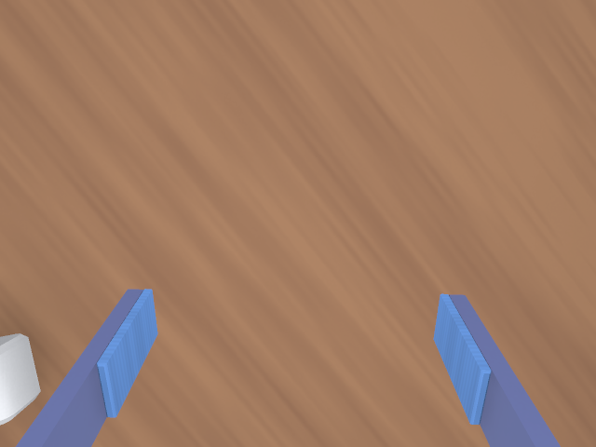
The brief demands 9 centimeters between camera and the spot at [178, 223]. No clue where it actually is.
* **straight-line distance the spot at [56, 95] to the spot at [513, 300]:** 18.2 centimeters
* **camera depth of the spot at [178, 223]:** 16.1 centimeters
